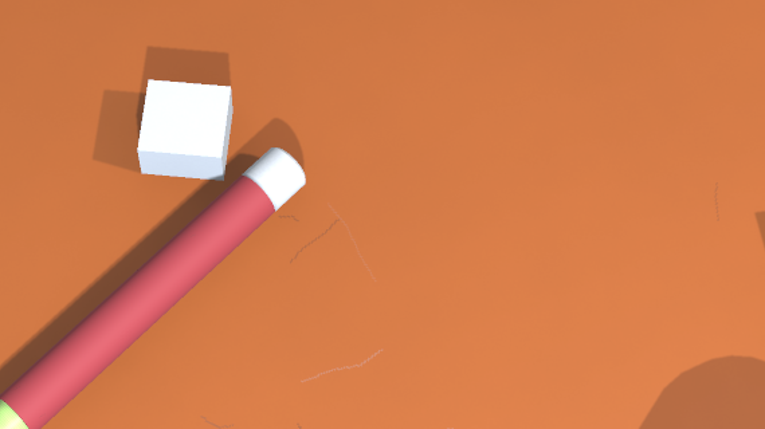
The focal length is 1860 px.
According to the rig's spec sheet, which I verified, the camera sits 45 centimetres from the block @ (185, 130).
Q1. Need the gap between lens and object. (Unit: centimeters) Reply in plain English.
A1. The block @ (185, 130) is at a depth of 45 centimetres.

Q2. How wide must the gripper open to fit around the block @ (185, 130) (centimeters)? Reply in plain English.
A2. The width across the block @ (185, 130) works out to 2.2 centimetres.

